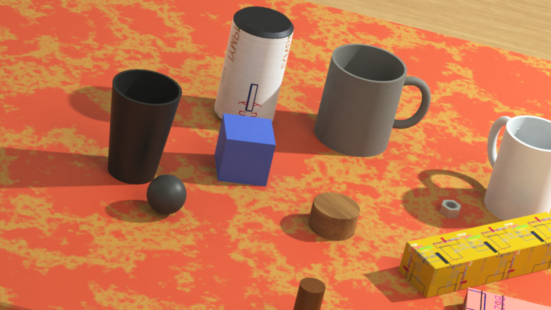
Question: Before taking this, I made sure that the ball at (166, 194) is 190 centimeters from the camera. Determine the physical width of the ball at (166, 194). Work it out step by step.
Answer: Depth = 190.0 cm (as stated)
Edge pixels: (149, 185), (183, 203)
Size in pixels = √((183 − 149)² + (203 − 185)²) = 38 px
Focal length ≈ 1940 px
Physical size = depth × size in pixels / focal length = 190.0 × 38 / 1940 = 3.7 cm
